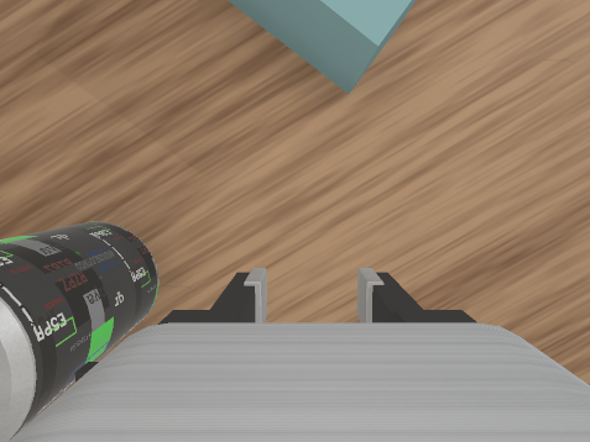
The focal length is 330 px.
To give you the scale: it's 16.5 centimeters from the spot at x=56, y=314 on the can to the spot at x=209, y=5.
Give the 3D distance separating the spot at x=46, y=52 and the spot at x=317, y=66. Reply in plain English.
Straight line: 14.7 centimeters.
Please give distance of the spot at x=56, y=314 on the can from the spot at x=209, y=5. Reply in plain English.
It's 16.5 centimeters, as stated.
